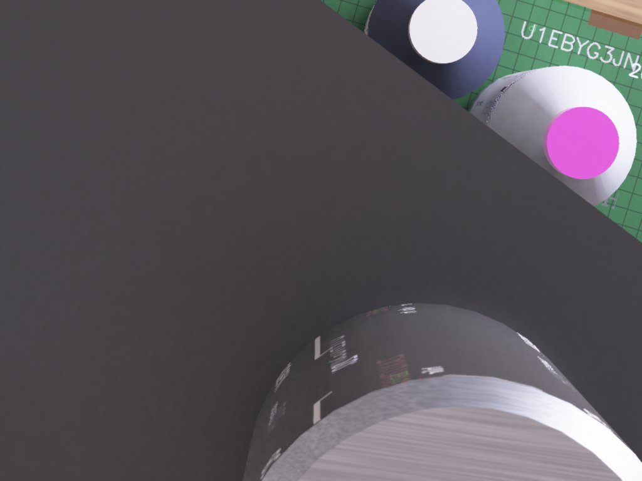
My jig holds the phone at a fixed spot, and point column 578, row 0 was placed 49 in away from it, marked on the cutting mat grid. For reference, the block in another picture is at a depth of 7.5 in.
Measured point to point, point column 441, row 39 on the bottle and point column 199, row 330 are 13.4 in apart.
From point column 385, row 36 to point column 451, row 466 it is 17.7 in.
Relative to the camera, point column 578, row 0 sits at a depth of 49 in.
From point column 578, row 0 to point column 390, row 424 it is 41.7 in.
